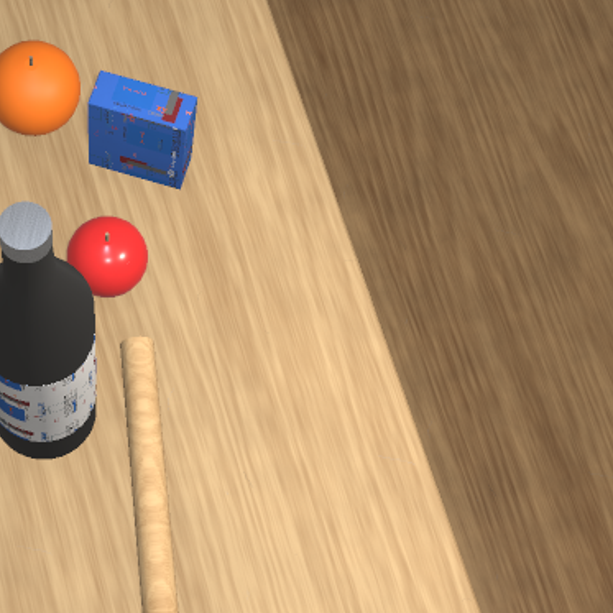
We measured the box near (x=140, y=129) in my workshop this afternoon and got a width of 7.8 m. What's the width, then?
7.8 m can't be right. It looks like about 7.8cm.
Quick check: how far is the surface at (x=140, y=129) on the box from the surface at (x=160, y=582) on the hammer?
33cm.
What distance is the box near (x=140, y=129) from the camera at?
113.9cm.
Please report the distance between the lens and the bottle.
93.6cm.
